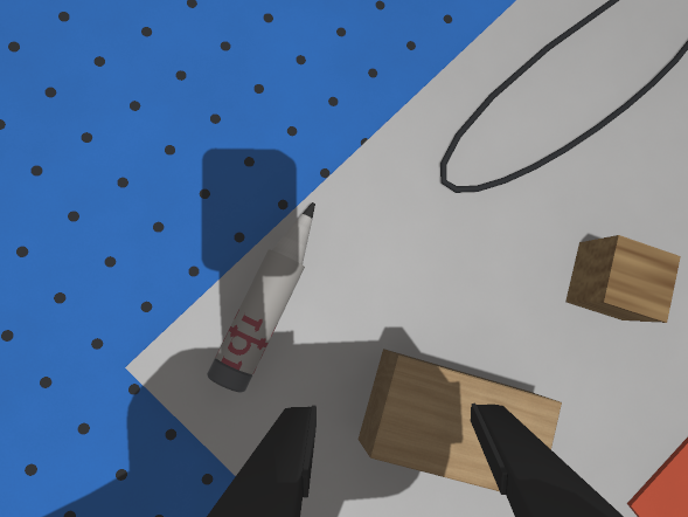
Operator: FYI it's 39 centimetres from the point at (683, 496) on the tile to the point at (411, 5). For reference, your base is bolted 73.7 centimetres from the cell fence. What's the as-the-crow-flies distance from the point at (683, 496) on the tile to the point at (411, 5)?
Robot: 39 centimetres
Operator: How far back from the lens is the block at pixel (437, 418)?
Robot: 29 centimetres
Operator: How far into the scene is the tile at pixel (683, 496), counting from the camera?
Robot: 34.8 centimetres
